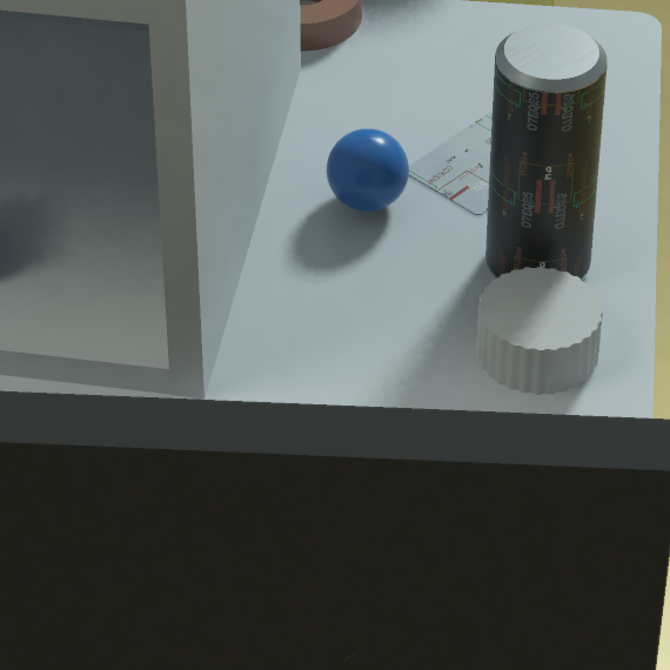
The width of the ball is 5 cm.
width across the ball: 5 cm.
